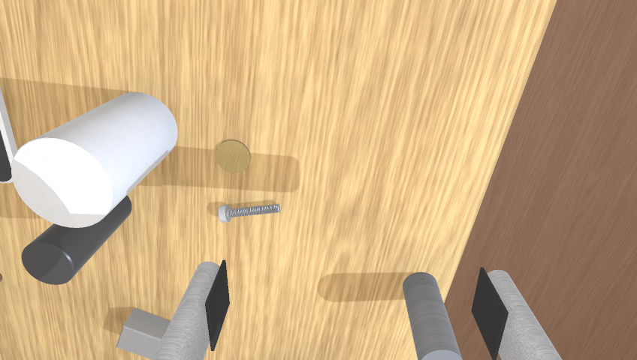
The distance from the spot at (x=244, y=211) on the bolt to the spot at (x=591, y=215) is 1.399 metres.
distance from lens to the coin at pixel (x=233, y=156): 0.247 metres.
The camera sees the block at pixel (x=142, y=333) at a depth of 0.29 metres.
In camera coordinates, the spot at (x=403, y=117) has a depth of 0.234 metres.
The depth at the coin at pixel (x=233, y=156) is 0.247 metres.
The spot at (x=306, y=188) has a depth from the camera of 0.256 metres.
